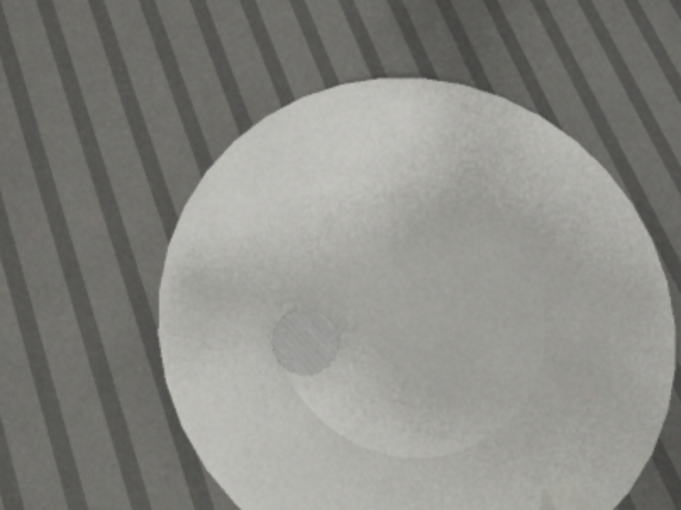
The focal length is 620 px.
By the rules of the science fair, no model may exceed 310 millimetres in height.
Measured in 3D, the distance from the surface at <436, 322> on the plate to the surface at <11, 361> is 132 millimetres.
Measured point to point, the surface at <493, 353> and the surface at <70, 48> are 177 millimetres apart.
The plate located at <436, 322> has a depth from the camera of 198 millimetres.
